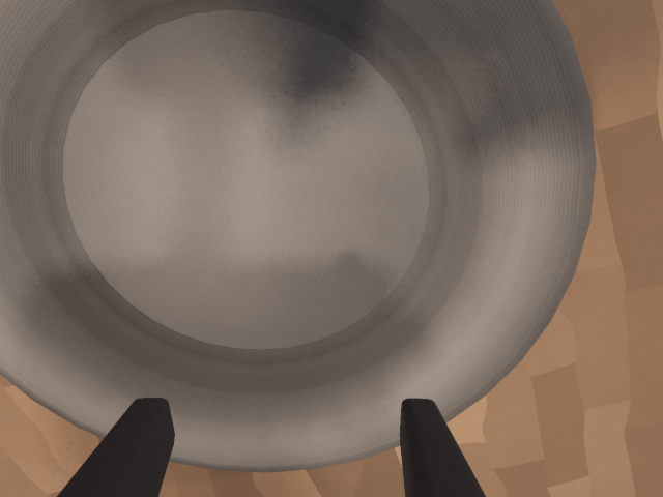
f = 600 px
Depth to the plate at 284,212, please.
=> 16.1 cm
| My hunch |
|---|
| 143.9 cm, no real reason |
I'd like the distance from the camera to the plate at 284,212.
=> 16.1 cm
